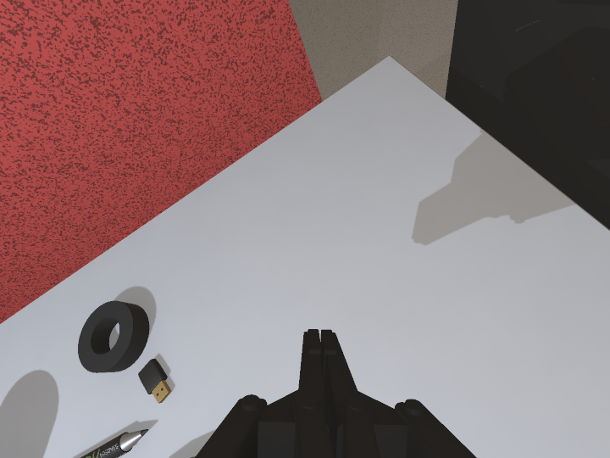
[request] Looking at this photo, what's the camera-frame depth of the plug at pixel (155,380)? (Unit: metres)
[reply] 0.252
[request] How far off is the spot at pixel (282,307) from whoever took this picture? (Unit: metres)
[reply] 0.25
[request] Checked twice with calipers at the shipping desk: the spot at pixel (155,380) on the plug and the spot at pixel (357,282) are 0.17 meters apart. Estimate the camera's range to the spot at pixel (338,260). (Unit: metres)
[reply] 0.229
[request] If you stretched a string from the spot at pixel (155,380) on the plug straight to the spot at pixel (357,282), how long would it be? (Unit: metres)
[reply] 0.17
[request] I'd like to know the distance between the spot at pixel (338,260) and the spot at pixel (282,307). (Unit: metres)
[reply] 0.055
